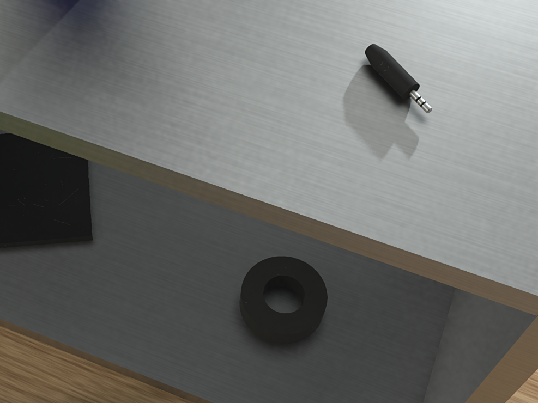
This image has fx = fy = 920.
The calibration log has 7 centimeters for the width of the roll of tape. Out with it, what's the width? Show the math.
Real size = 7.0 cm (as stated)
Answer: 7.0 cm
